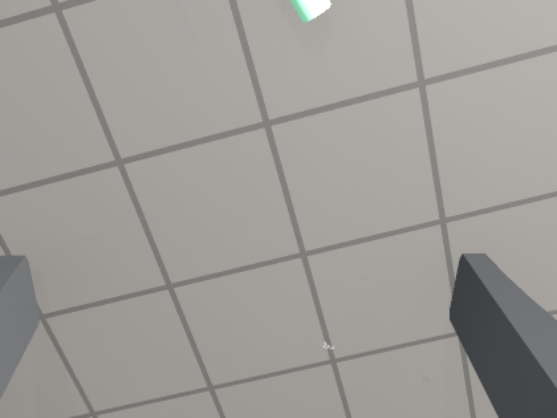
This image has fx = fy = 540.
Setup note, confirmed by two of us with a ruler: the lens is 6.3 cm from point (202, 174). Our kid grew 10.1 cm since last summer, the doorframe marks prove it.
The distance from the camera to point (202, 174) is 6.3 cm.
